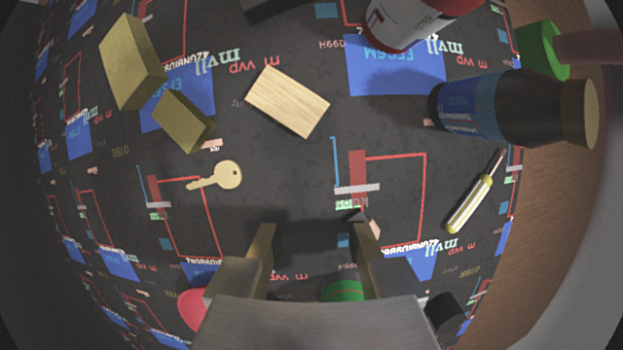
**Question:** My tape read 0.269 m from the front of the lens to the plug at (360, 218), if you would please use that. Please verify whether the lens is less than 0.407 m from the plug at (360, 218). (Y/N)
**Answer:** Y

